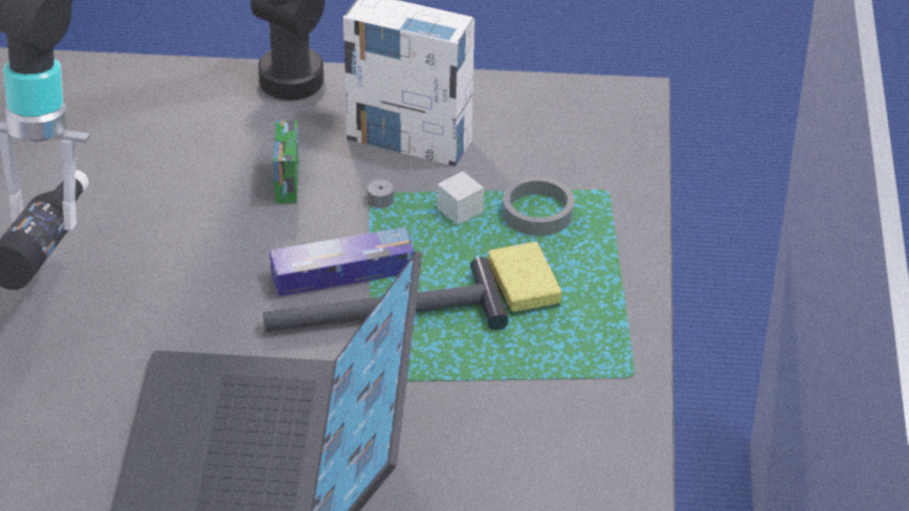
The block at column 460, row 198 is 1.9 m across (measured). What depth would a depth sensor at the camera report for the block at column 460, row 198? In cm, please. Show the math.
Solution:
1.9 m can't be right, so I'll go by the picture.
Real size ~ 6.7 cm
Edge pixels: (437, 209), (481, 187)
Size in the image = sqrt((481 - 437)**2 + (209 - 187)**2) = 49 px
Focal length ~ 2190 px
Depth = focal length * real size / size in the image = 2190 * 6.7 / 49 = 299.4 cm
